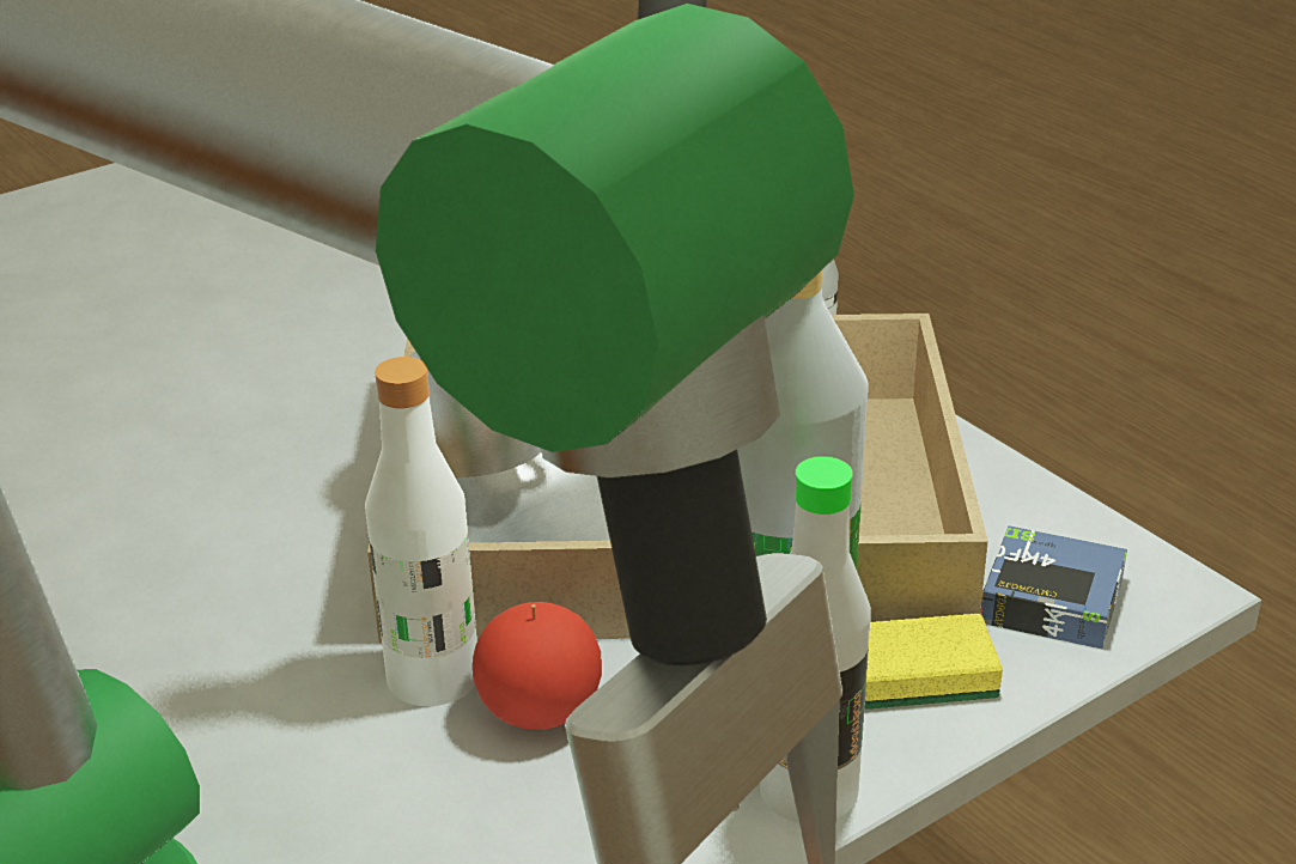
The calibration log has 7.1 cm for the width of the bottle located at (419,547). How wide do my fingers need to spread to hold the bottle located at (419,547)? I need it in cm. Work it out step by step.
Physical span = 7.1 cm, as given
So the width is 7.1 cm.
